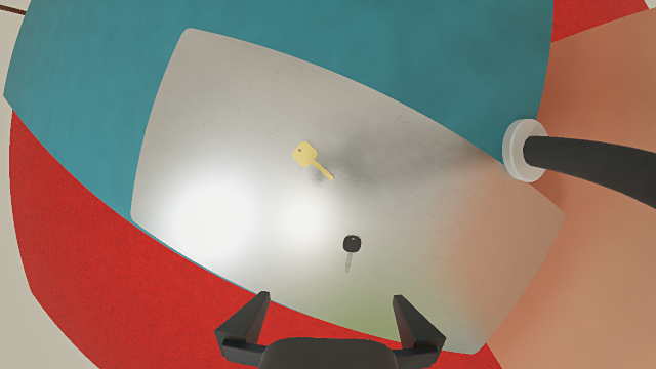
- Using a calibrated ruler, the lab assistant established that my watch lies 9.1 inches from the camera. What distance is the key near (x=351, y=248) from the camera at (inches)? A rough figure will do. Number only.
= 12
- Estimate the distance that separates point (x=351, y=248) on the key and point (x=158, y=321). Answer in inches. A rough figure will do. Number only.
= 82
